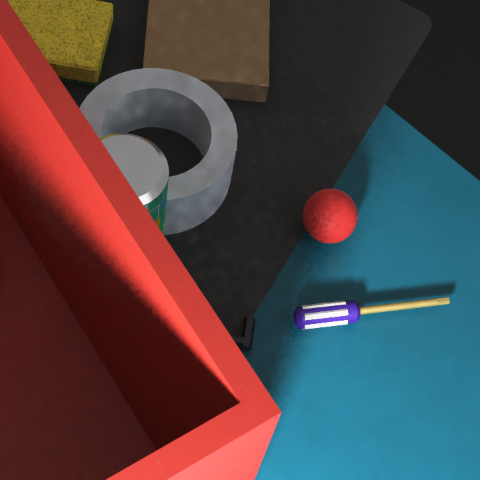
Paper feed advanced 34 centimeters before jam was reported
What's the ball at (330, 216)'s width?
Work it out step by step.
Distance ≈ 74.1 cm
Edges: (311, 196), (349, 235)
Size in the image = √((349 − 311)² + (235 − 196)²) = 54 px
Focal length ≈ 1040 px
Actual size = distance × size in the image / focal length = 74.1 × 54 / 1040 = 3.8 cm
